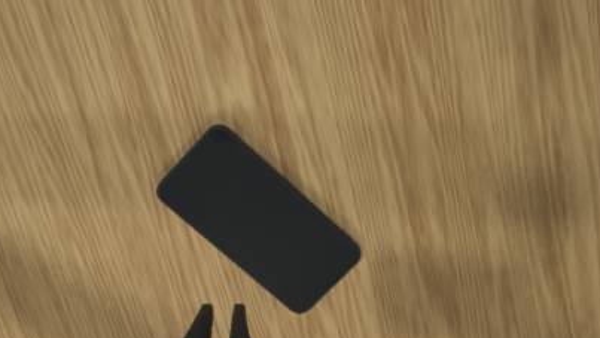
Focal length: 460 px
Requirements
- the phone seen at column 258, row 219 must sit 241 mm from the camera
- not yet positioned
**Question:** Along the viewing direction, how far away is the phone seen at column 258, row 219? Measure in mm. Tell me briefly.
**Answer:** 320 mm from the camera.

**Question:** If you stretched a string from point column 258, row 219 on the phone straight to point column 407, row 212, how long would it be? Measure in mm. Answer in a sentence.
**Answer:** That's roughly 107 mm.

